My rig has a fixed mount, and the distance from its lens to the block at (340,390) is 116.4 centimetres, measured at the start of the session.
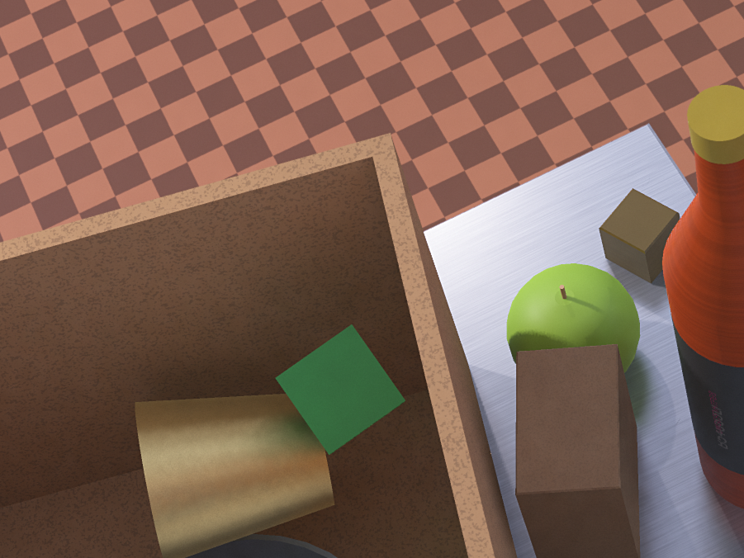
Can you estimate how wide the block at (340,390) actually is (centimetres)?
4.5 centimetres.
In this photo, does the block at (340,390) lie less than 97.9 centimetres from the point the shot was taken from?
No.
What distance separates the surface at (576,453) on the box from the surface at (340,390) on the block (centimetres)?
12.4 centimetres.
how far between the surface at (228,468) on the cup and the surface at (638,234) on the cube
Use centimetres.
27.8 centimetres.
